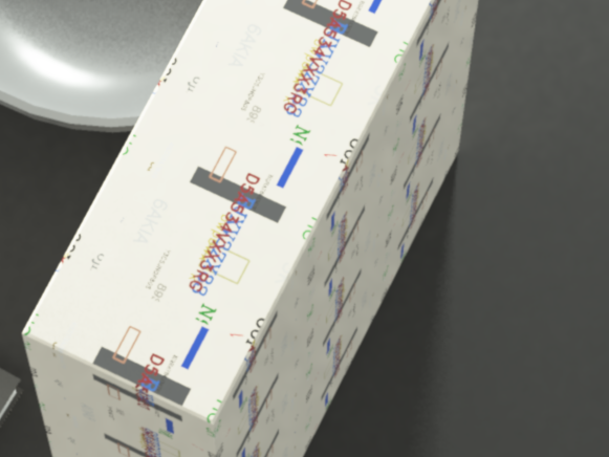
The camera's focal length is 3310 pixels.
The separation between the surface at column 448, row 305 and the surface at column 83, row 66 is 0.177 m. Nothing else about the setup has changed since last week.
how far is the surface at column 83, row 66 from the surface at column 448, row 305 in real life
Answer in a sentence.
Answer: That's given as 0.177 m.
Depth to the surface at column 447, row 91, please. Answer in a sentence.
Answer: The camera is 1.217 m from the surface at column 447, row 91.
